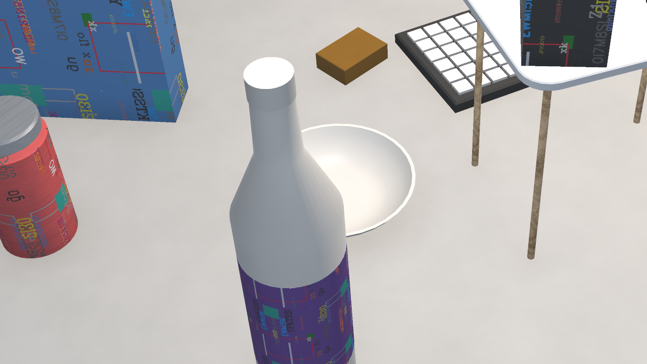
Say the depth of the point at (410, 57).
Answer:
Around 111 centimetres.
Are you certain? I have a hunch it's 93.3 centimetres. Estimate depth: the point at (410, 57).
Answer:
111 centimetres.
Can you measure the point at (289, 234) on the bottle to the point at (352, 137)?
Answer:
About 33.6 centimetres, straight-line.
